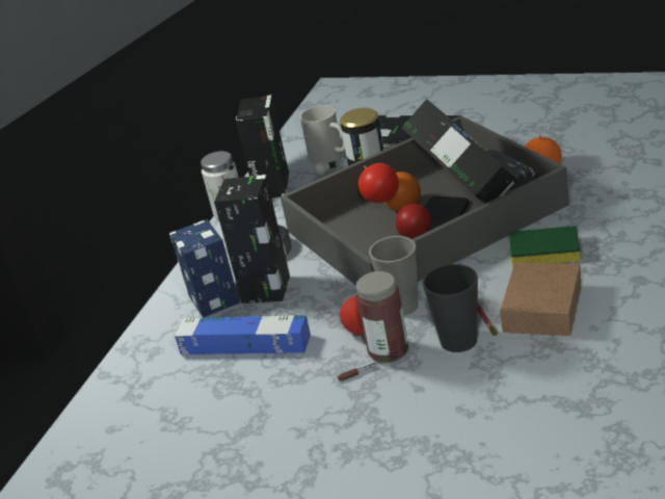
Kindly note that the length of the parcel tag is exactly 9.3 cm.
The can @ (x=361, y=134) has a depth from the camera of 207 cm.
